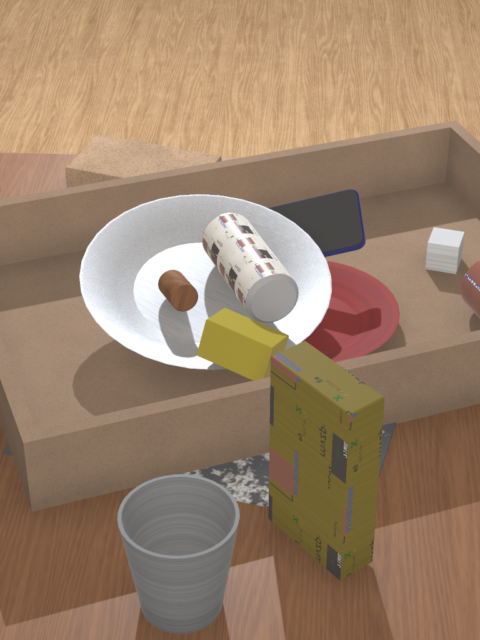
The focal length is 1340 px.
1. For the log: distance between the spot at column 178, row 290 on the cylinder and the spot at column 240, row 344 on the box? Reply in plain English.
Close to 10.9 cm.
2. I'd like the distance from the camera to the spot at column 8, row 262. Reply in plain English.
I'd estimate 144 cm.
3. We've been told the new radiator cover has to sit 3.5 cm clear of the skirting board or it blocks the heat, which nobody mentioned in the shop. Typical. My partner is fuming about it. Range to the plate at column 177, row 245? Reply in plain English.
Roughly 137.4 cm from the viewpoint.
